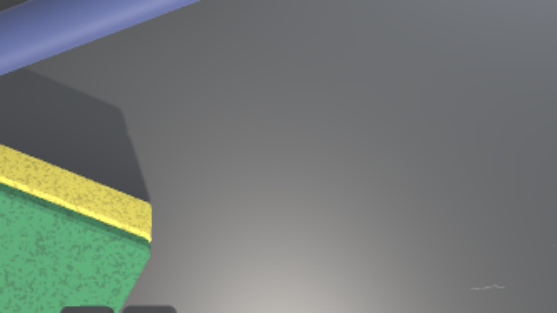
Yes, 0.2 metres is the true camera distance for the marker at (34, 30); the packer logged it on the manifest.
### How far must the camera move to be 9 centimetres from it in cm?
11 centimetres.

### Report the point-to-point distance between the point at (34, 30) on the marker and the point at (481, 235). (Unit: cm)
16.4 centimetres.

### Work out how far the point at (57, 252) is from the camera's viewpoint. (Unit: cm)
22.1 centimetres.

